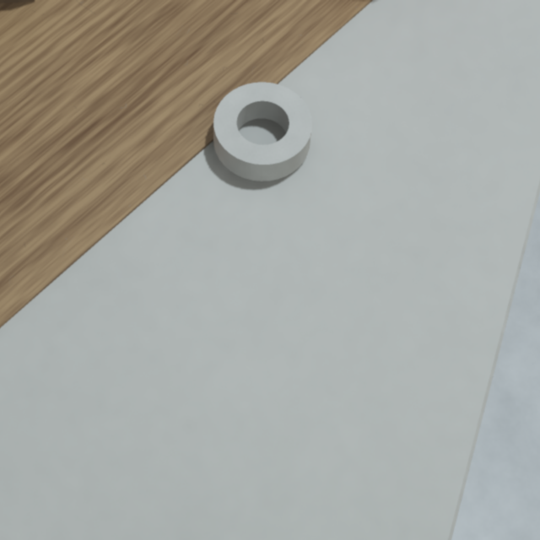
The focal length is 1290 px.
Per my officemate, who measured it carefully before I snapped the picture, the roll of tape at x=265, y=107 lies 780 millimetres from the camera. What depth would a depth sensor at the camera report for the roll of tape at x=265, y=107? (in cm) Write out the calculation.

Depth: about 78.0 cm (as stated)
No estimate is needed, so the answer is 78.0 cm.
